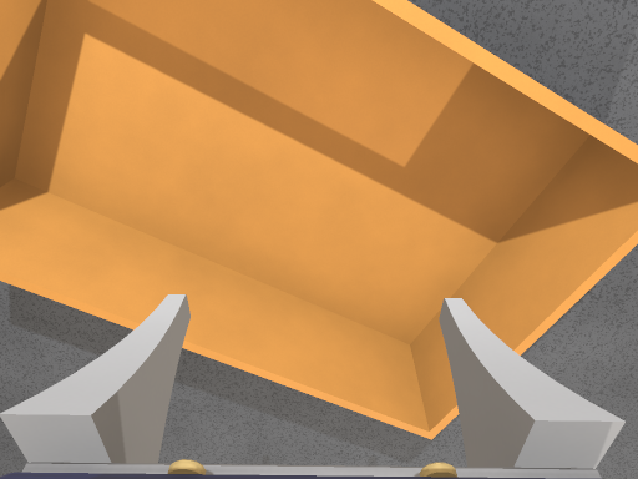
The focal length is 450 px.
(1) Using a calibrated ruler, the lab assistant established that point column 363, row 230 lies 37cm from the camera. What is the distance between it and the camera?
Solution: 37cm
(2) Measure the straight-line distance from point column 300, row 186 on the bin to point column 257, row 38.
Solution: approx. 11cm
